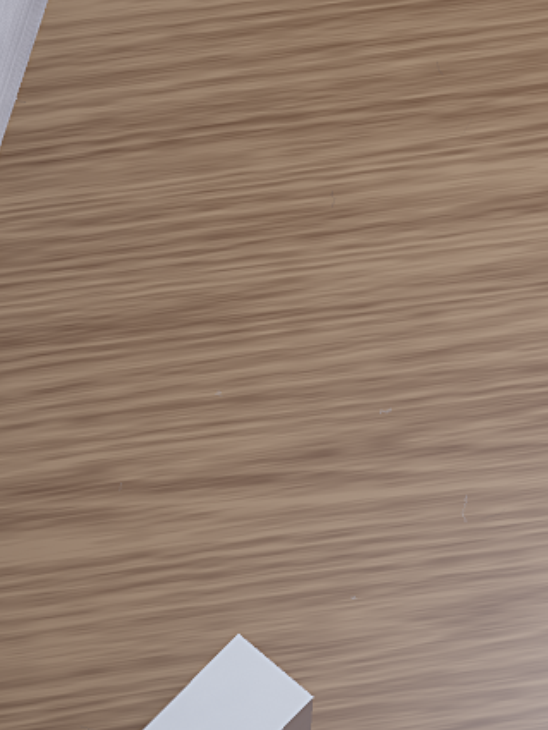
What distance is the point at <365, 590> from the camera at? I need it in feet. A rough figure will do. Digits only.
5
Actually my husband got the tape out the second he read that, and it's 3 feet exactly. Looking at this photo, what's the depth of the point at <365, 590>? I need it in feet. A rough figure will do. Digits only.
3
